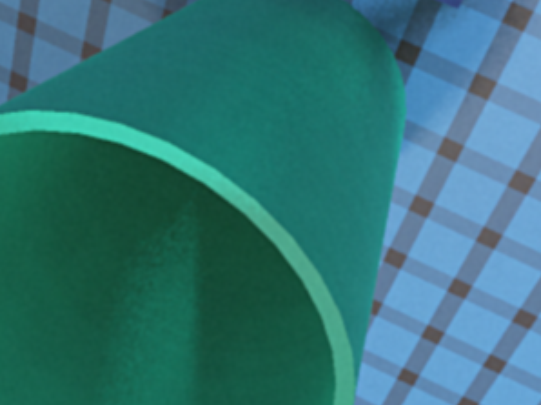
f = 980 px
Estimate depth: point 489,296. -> 236 mm
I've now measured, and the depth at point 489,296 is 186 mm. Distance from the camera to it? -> 186 mm
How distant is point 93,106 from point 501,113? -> 81 mm
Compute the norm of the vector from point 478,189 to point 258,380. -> 54 mm
